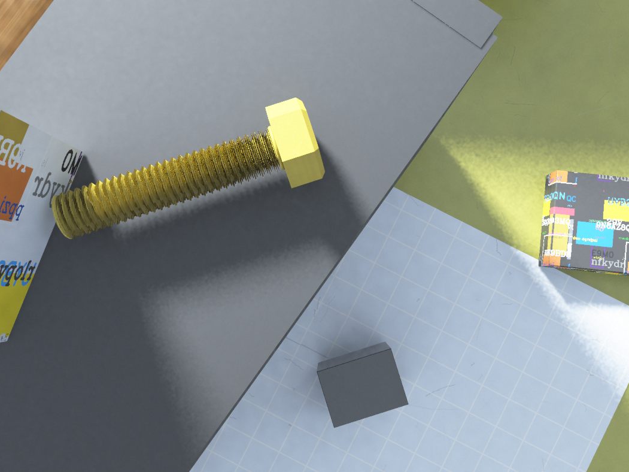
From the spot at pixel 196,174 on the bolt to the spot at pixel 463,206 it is 305 mm.
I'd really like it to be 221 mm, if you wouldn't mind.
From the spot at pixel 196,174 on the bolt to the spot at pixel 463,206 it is 305 mm.
